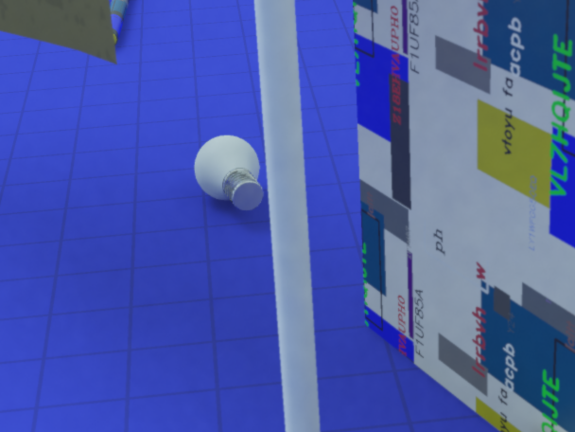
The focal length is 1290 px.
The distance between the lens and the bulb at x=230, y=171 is 0.462 meters.
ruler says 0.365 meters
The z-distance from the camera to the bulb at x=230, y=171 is 0.365 meters.
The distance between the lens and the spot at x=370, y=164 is 0.289 meters.
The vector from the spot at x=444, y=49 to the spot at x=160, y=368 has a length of 0.104 meters.
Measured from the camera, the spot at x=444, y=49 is 0.25 meters away.
